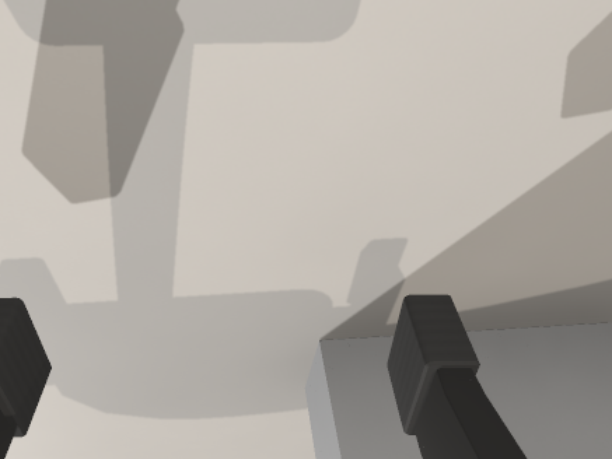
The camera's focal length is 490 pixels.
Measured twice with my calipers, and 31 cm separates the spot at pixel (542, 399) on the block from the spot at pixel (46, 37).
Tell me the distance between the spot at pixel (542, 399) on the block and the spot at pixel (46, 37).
A straight line from the spot at pixel (542, 399) on the block to the spot at pixel (46, 37) would be 31 cm long.
